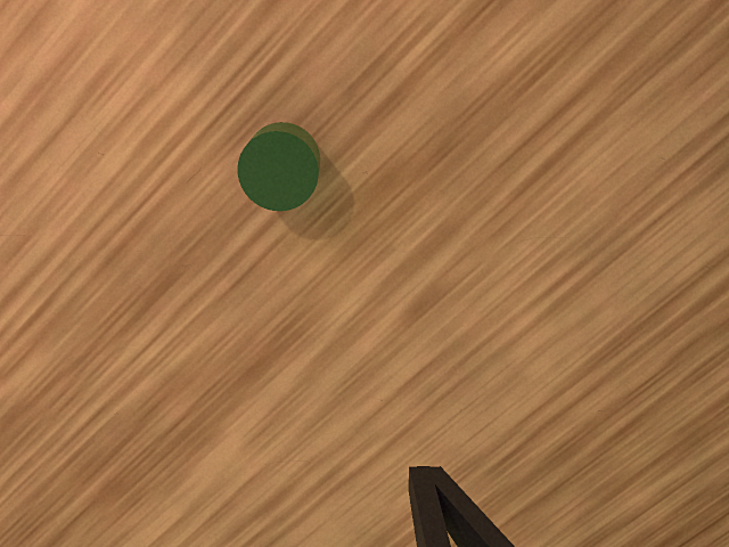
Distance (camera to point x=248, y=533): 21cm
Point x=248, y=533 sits 21cm from the camera.
